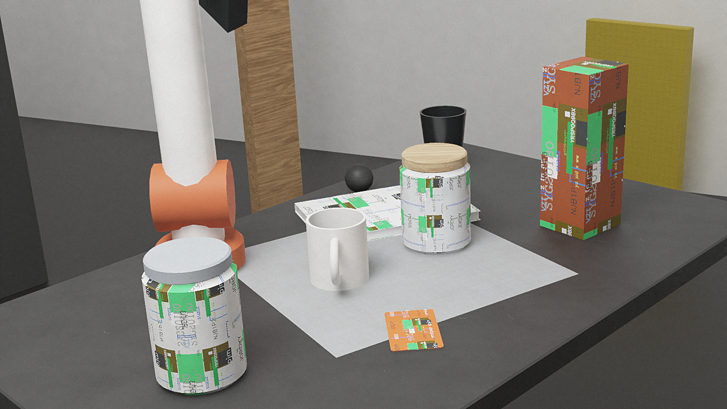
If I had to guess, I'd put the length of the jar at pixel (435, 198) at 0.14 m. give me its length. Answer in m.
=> about 0.141 m
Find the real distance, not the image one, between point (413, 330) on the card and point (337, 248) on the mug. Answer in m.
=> about 0.129 m
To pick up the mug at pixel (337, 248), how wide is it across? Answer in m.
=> about 0.069 m
